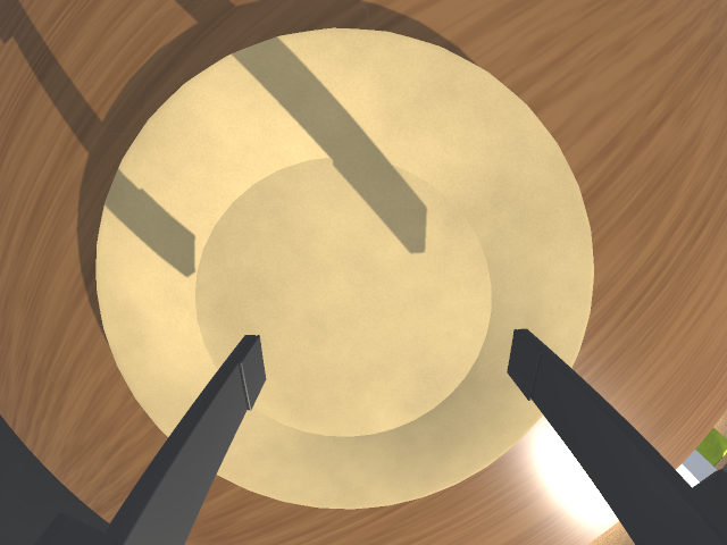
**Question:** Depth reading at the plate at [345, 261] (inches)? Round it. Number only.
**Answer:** 5

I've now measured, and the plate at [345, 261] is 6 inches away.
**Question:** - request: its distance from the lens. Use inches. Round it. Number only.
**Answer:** 6

